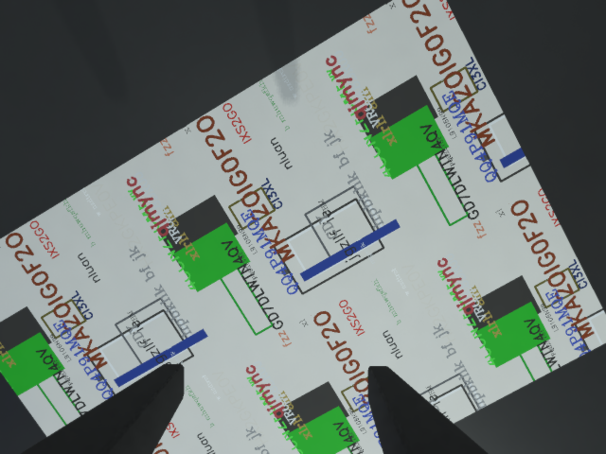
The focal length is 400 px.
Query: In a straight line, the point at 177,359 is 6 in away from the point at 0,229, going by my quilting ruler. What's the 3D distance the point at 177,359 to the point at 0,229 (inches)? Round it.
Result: 6 in
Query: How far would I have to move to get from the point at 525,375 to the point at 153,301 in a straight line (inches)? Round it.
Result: 11 in
